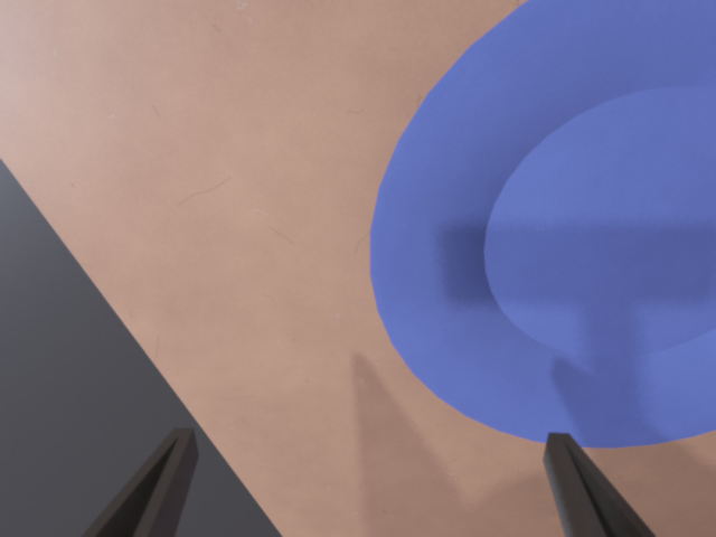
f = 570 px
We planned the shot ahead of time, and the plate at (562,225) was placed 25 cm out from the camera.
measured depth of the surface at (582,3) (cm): 19
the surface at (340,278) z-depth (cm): 28
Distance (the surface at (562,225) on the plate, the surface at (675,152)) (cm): 5
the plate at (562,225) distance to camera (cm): 25
